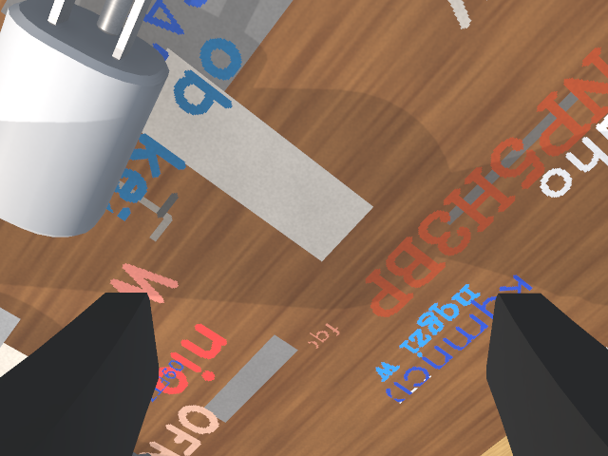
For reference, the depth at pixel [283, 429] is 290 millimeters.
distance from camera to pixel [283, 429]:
290 millimeters
